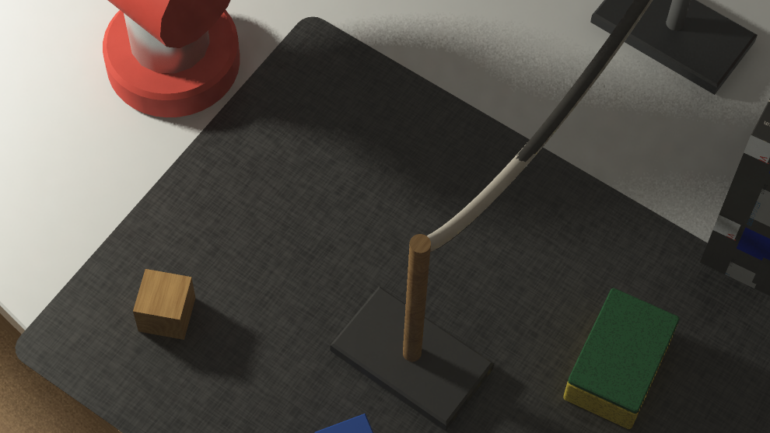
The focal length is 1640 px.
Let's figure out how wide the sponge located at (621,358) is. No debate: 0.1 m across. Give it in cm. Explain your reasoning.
True size ≈ 10.0 cm (as stated)
There's nothing to calculate: the width is 10.0 cm.
